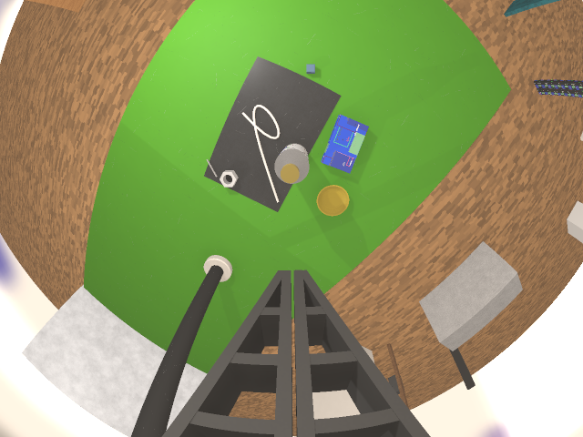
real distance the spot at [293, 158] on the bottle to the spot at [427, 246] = 1.496 m
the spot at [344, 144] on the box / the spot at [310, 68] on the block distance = 0.194 m
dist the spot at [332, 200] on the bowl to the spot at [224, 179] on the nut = 0.281 m
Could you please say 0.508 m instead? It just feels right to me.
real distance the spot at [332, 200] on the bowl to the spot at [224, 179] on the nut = 0.281 m
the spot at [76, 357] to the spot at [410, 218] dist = 2.023 m
